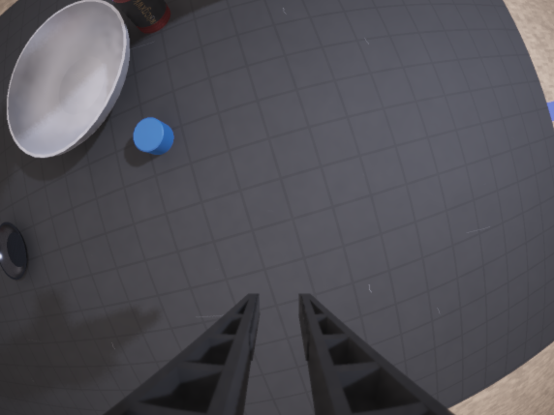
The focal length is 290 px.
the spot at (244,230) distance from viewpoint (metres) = 0.27
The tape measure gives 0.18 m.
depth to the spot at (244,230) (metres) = 0.18
